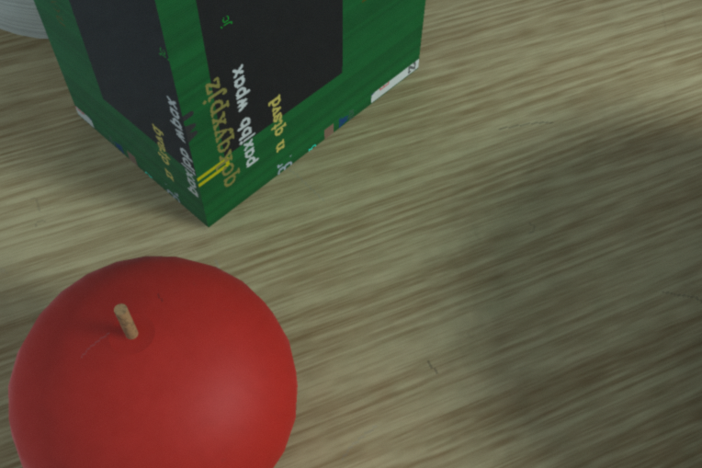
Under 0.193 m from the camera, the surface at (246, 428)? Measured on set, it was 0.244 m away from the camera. no
